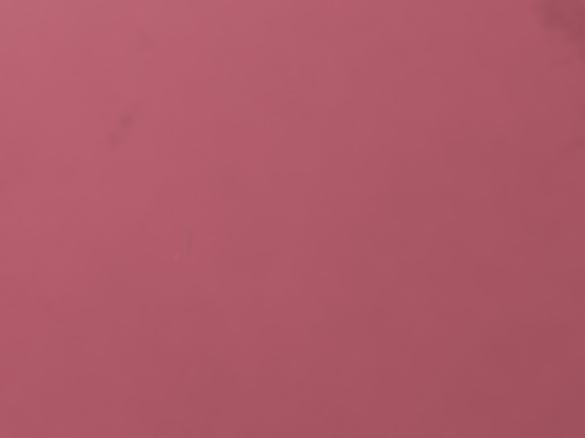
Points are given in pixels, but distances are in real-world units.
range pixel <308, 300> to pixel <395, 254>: 24 mm
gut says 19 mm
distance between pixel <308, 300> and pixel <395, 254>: 24 mm
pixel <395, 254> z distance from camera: 176 mm
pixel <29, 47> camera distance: 161 mm
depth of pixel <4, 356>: 185 mm
